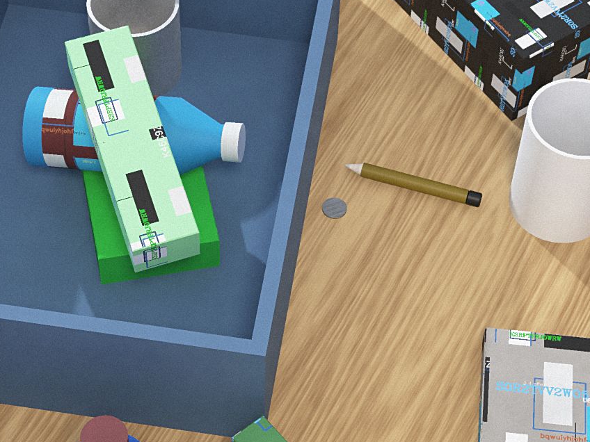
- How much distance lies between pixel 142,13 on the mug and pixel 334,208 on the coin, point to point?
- About 0.24 metres
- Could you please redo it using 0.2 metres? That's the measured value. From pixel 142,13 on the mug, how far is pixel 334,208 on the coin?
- 0.2 metres
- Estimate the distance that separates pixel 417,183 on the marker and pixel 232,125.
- About 0.14 metres
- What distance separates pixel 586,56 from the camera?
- About 1.15 metres
